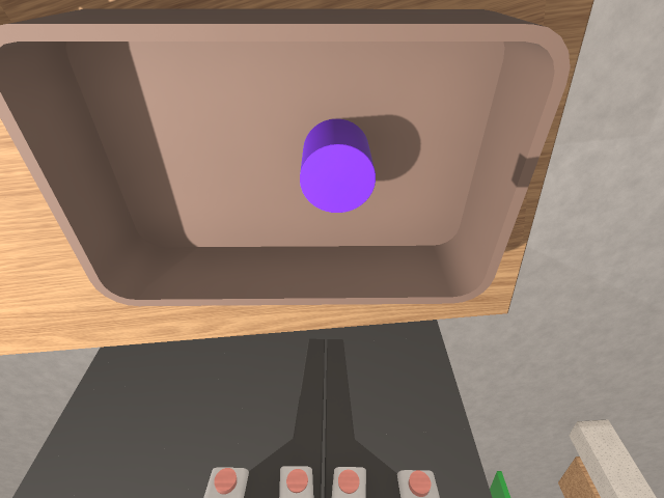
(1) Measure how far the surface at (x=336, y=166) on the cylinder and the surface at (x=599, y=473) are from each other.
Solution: 2.762 meters
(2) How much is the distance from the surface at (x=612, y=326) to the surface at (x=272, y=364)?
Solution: 1.749 meters
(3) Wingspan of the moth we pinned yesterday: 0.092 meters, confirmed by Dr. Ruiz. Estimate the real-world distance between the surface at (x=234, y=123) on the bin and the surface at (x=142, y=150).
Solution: 0.071 meters
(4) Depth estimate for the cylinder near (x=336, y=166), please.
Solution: 0.221 meters
